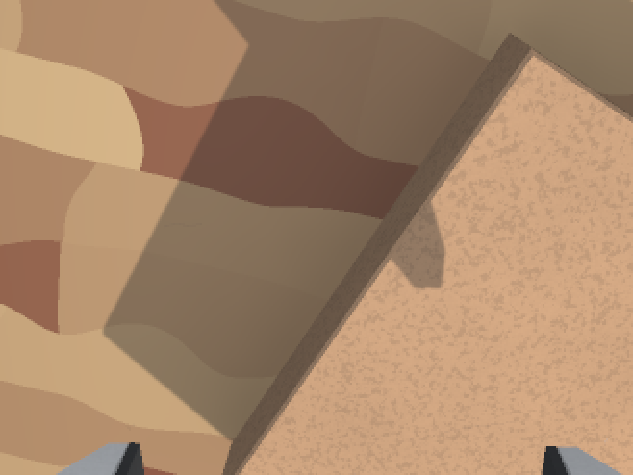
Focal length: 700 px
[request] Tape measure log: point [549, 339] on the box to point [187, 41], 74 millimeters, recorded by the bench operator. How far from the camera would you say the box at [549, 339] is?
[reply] 108 millimeters
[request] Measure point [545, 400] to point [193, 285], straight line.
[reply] 66 millimeters
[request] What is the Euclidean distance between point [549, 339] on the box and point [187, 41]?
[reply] 74 millimeters
